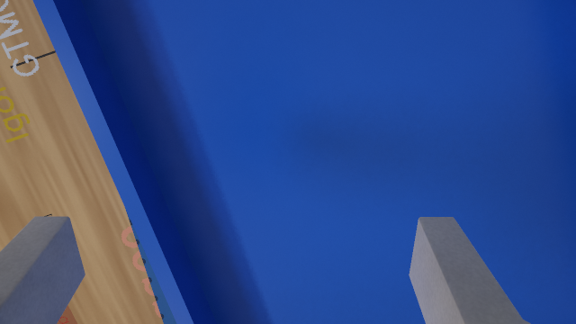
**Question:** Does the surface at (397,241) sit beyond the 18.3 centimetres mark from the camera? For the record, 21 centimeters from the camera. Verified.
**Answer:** yep

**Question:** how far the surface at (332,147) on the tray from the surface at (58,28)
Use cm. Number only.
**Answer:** 11.5

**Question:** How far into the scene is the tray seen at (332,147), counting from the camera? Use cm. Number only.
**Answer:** 19.8

